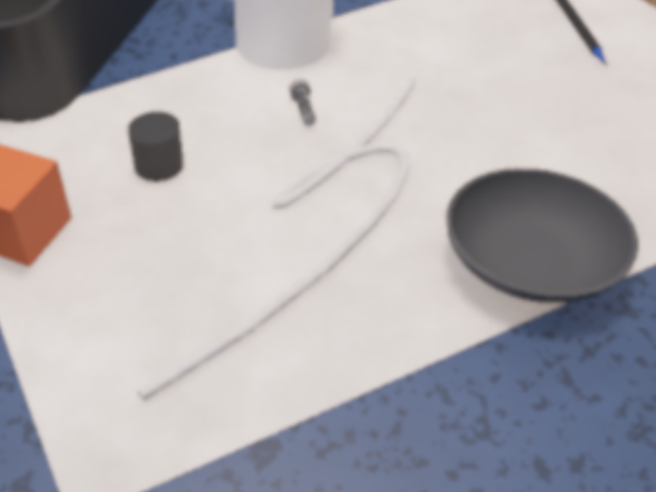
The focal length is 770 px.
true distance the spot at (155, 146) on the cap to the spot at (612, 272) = 25.8 centimeters
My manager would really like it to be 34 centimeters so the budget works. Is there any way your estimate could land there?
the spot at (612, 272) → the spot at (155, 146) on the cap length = 25.8 centimeters
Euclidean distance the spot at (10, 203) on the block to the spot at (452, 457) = 25.5 centimeters
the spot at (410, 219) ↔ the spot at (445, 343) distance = 9 centimeters
